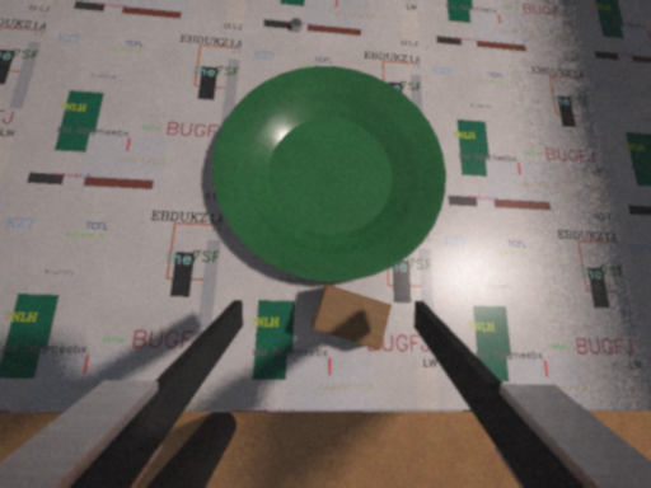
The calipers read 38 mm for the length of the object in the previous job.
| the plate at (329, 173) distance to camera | 231 mm. |
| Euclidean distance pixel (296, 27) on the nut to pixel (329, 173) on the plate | 142 mm. |
